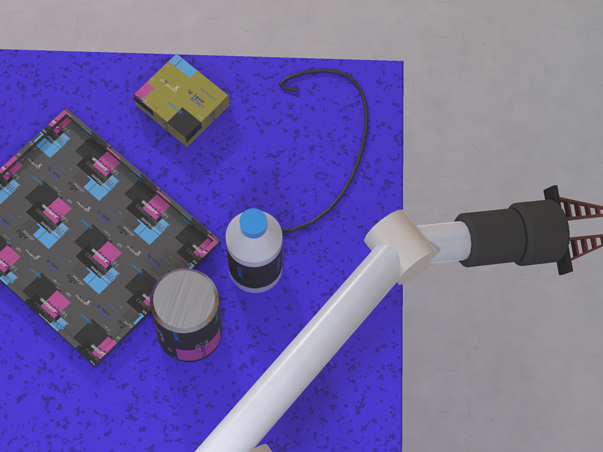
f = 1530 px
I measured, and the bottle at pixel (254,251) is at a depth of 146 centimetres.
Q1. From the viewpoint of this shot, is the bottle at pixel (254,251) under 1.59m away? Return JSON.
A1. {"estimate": true}

